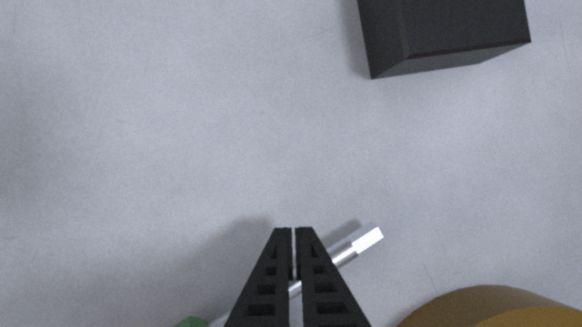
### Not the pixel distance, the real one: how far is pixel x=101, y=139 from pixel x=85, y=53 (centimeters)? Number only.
2.6

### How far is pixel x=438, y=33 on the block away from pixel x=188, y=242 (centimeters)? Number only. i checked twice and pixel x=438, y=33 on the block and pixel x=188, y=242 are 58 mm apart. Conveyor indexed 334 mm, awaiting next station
5.8

